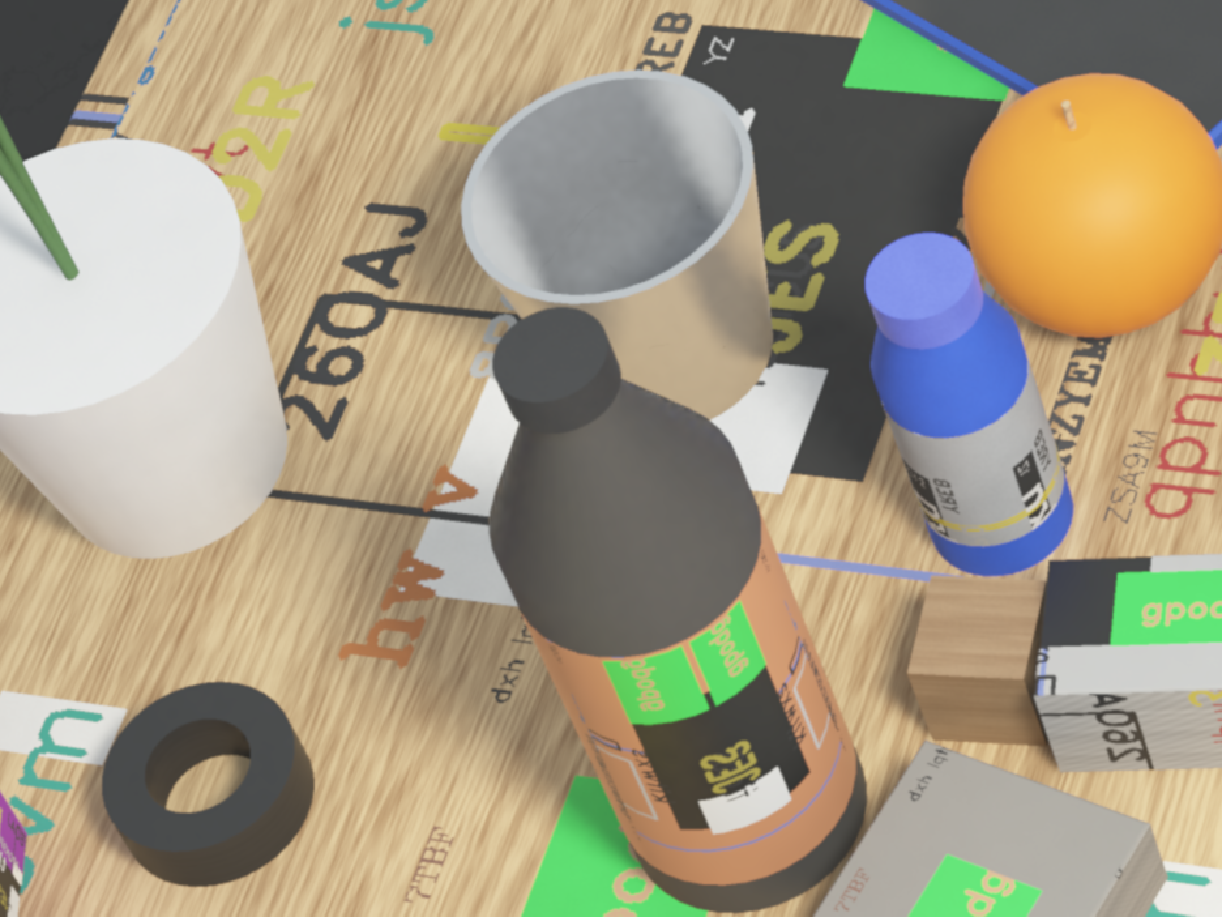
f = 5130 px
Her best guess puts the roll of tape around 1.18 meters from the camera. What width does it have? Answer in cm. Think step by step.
Depth ≈ 146.4 cm
Endpoints: (119, 832), (297, 735)
Span in the image = sqrt((297 - 119)^2 + (832 - 735)^2) = 203 px
Actual span = depth * span in the image / focal length = 146.4 * 203 / 5130 = 5.8 cm
